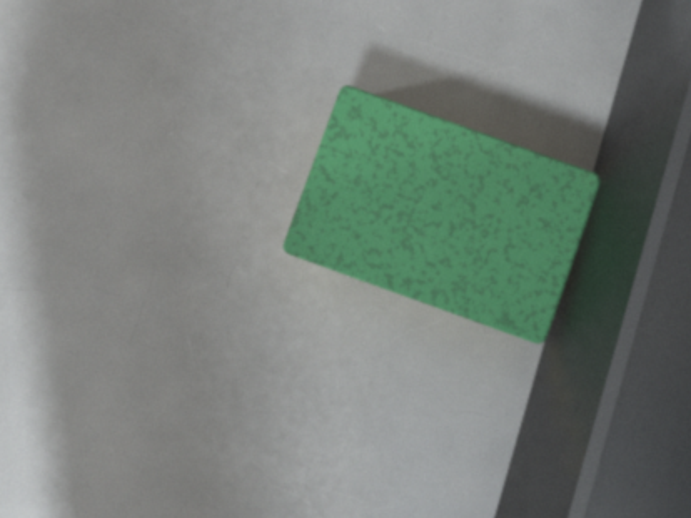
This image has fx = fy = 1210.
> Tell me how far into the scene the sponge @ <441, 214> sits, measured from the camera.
489 mm.
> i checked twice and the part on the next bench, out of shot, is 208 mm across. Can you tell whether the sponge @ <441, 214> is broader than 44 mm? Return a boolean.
True
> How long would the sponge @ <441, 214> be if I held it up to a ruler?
112 mm.
